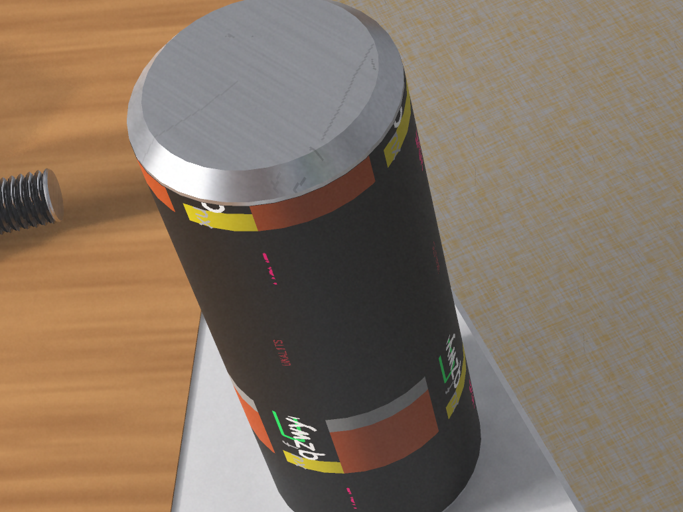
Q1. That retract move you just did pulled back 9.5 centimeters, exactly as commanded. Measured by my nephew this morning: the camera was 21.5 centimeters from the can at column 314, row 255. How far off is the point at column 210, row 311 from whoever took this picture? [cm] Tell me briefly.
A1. It's 23.5 centimeters away.

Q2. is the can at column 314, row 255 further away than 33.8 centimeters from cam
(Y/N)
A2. N

